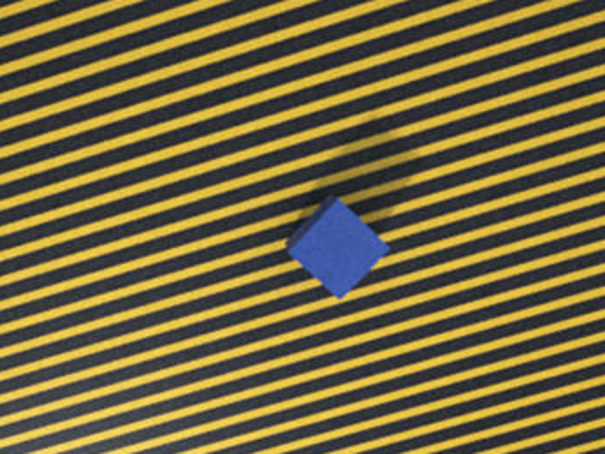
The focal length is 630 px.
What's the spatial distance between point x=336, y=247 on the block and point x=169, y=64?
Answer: 112 mm or so.
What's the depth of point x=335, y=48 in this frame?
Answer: About 294 mm.
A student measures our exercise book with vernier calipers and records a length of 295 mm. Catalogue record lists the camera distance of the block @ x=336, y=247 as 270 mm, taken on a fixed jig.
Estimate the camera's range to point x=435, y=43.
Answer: It's 295 mm away.
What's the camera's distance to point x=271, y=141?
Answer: Depth: 294 mm.
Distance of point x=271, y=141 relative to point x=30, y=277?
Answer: 131 mm
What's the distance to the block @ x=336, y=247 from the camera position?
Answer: That's given as 270 mm.
